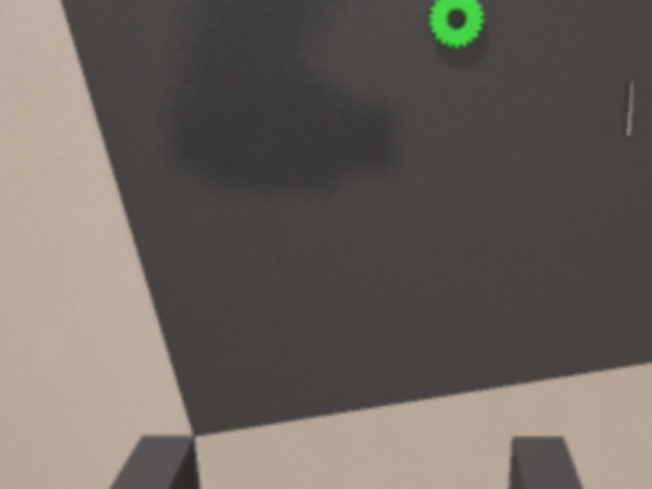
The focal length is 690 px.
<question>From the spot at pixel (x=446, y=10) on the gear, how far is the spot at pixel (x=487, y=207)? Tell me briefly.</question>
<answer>Just about 4.8 inches.</answer>
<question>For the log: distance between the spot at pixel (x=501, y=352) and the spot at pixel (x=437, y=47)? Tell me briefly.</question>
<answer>Somewhere around 7.9 inches.</answer>
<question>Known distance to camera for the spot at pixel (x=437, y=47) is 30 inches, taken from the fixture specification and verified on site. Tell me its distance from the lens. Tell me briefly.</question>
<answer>It's 30 inches away.</answer>
